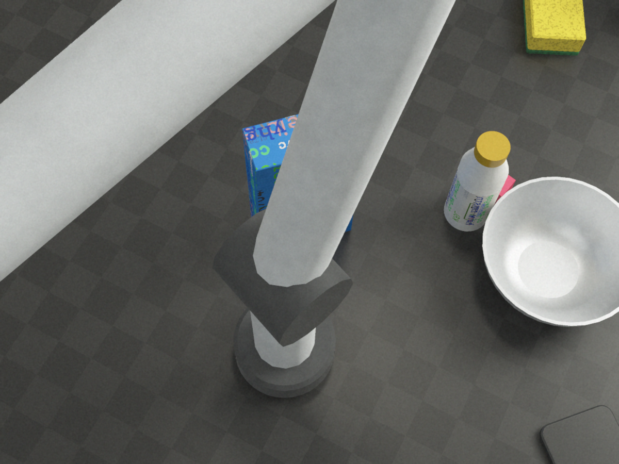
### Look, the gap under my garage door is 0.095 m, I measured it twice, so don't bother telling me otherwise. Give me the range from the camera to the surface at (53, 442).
about 0.811 m

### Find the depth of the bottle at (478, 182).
about 0.811 m

